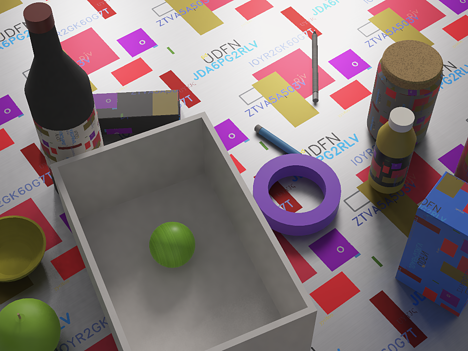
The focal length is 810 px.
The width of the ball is 5.5 cm.
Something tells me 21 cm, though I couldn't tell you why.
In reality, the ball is 5.5 cm wide.
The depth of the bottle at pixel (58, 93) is 91 cm.
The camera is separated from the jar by 101.8 cm.
